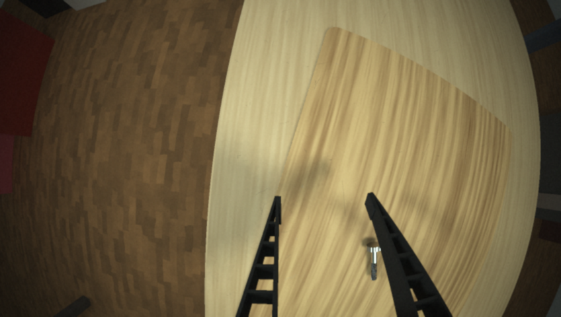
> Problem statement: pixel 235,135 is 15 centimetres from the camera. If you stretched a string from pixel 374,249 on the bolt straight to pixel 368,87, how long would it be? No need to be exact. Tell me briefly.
12 centimetres
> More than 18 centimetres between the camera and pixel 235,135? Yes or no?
No
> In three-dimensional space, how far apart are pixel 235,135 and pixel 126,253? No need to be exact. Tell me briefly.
81 centimetres
